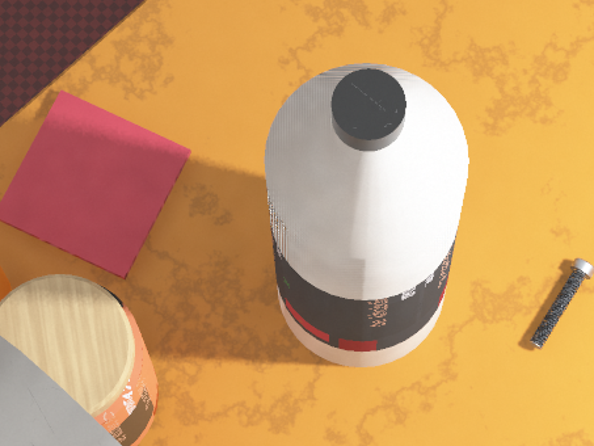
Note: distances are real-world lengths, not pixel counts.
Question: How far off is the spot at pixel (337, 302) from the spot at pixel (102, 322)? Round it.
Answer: Around 11 cm

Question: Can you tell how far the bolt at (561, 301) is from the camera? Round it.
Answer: Around 122 cm

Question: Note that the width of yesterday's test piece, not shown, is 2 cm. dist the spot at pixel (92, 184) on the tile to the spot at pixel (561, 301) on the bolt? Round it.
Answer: Around 25 cm

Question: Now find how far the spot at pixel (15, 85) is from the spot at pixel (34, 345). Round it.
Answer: Around 117 cm

